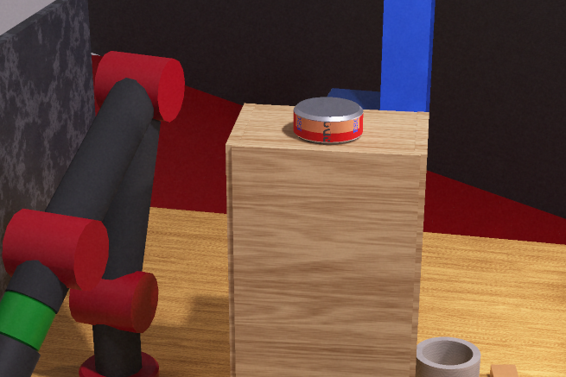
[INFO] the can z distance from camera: 1.54 m
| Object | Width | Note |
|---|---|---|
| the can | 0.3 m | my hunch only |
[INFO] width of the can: 0.08 m
